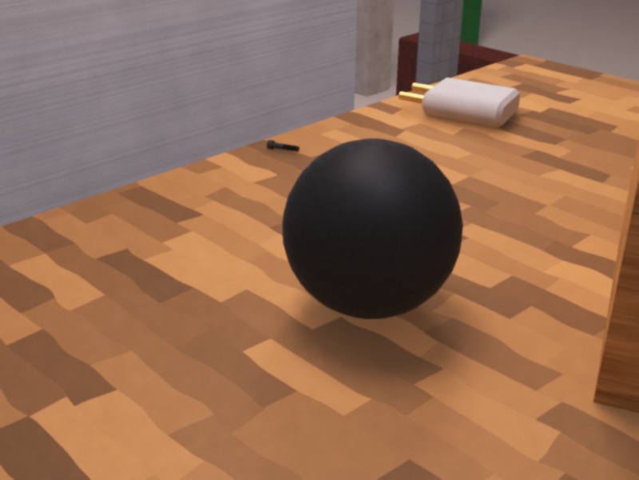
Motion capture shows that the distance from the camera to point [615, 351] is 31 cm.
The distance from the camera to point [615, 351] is 31 cm.
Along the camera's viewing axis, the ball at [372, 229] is 32.6 cm out.
